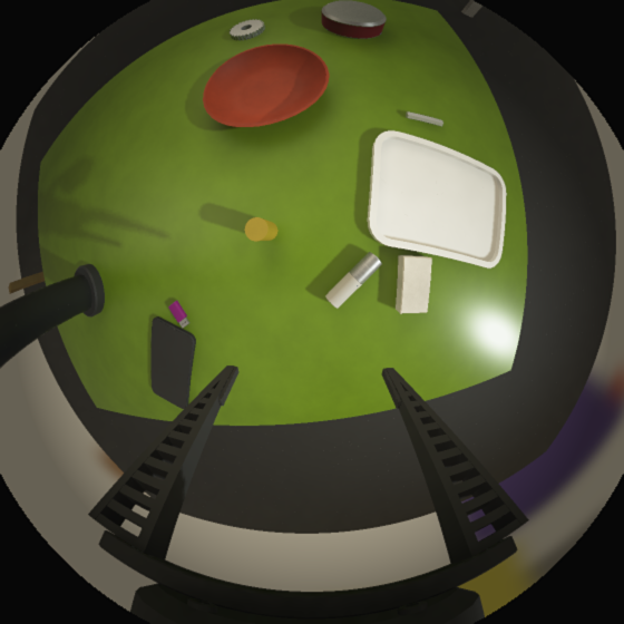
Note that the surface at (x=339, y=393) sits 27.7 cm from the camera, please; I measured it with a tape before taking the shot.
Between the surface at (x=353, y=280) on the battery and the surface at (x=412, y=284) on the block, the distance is 6.4 cm.
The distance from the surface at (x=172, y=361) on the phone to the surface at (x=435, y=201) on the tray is 39.2 cm.
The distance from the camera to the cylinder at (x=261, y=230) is 17 cm.
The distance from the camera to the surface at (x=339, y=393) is 27.7 cm.
